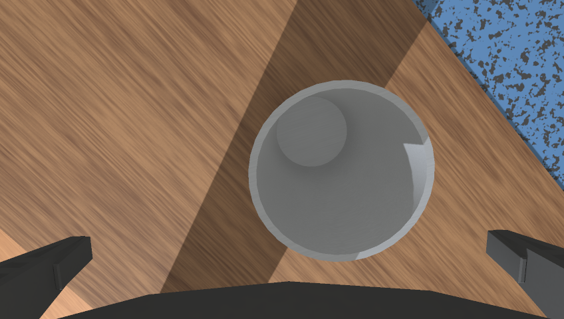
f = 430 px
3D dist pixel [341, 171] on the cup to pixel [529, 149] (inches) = 5
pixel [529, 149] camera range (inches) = 11
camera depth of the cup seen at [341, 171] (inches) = 10
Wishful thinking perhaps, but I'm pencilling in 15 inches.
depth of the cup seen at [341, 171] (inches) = 10
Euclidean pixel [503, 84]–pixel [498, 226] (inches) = 4
